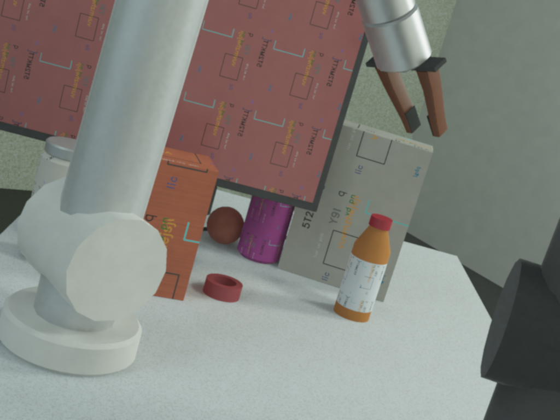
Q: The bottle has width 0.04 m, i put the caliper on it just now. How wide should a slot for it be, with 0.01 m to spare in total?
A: 0.05 m
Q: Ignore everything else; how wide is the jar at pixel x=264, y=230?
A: about 0.05 m
